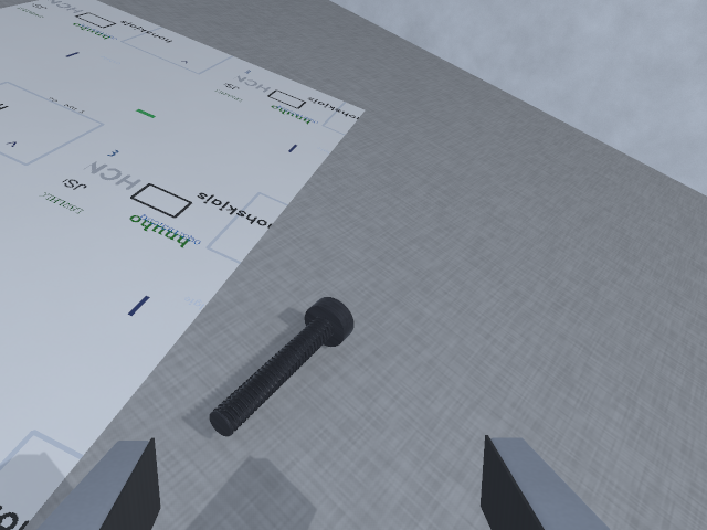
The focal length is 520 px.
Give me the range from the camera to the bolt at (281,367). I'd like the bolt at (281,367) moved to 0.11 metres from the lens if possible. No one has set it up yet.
approx. 0.143 metres
